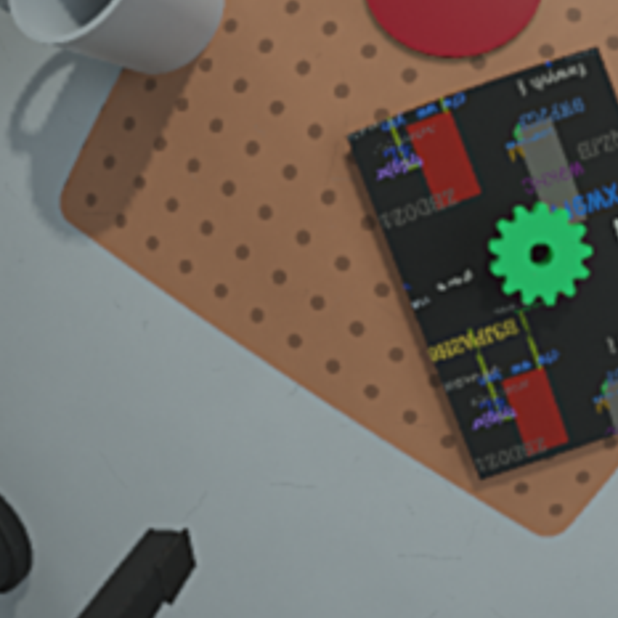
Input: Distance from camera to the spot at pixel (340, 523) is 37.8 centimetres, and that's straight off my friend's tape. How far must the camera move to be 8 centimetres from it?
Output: 29.8 centimetres.
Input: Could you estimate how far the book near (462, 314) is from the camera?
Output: ~32.5 centimetres.
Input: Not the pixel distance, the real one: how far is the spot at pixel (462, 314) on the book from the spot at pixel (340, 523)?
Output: ~15.5 centimetres.
